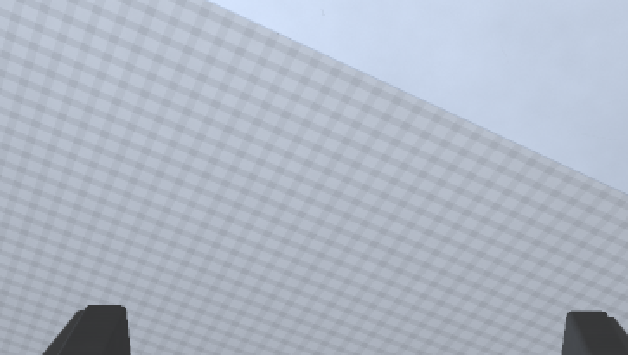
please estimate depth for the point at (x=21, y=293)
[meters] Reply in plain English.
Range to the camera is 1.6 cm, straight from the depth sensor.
I think there's been a mix-up: it looks like 1.6 m, not 1.6 cm.
